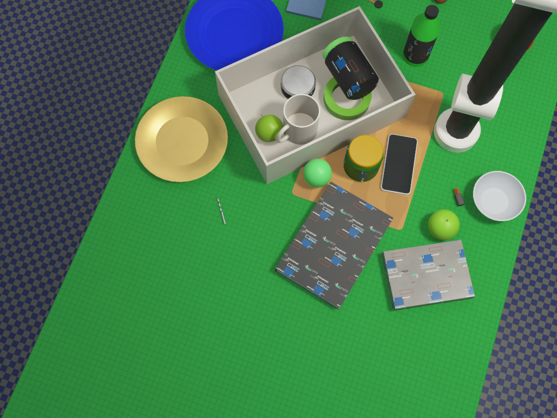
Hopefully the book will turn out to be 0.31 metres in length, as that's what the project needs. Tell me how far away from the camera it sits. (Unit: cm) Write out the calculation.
True span ≈ 24.7 cm
Endpoints: (306, 289), (361, 199)
Span in the image = √((361 - 306)² + (289 - 199)²) = 105 px
Focal length ≈ 720 px
Depth = focal length × true span / span in the image = 720 × 24.7 / 105 = 169.4 cm
